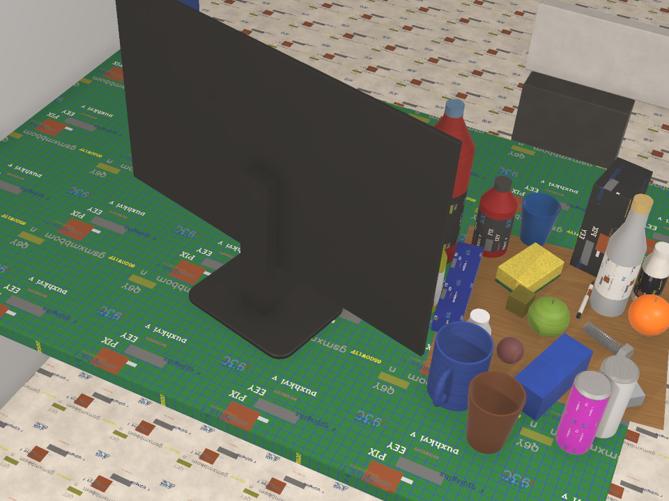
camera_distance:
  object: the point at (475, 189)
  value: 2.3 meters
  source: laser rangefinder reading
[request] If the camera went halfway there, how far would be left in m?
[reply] 1.15 meters
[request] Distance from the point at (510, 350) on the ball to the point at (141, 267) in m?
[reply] 0.78 meters
